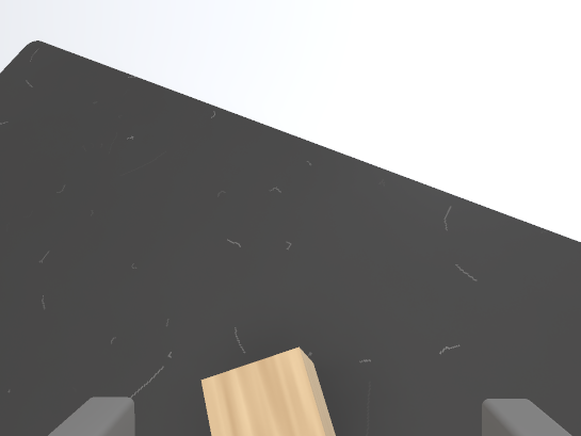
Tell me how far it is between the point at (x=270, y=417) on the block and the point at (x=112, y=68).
about 27.2 centimetres
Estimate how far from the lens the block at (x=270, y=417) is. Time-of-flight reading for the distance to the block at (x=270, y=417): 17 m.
About 17.1 centimetres, going by the photo. Is 17 m a typo?
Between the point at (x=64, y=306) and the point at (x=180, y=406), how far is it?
about 9.1 centimetres
